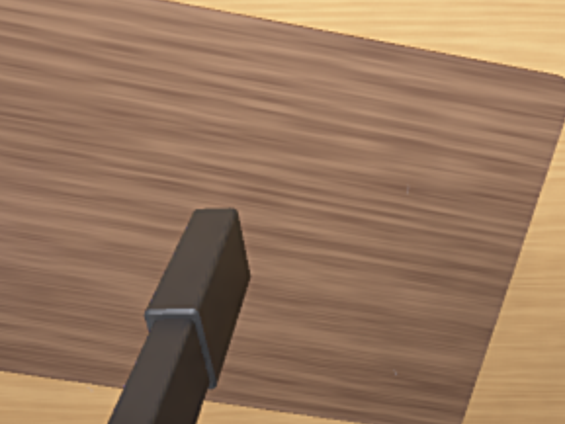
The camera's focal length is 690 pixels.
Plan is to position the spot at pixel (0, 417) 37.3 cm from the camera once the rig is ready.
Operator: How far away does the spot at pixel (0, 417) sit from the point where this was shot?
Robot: 42.5 cm
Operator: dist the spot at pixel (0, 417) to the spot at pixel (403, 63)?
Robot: 30 cm
